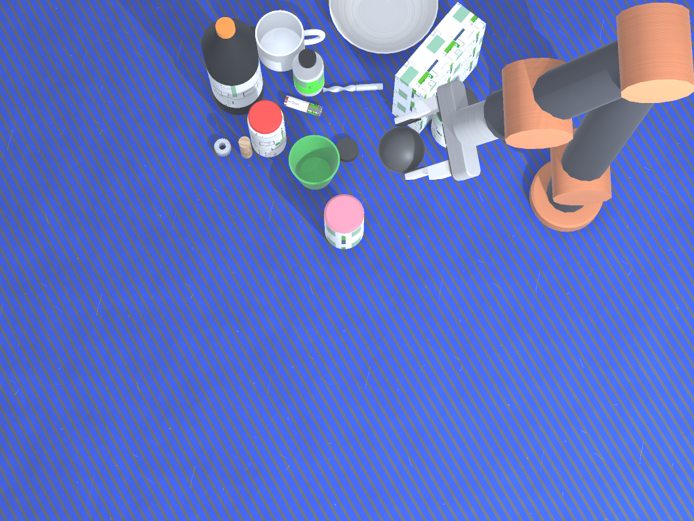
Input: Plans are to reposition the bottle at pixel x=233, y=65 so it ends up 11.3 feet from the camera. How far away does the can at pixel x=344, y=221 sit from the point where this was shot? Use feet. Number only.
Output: 8.5
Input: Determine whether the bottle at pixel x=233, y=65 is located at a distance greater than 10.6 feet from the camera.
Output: no
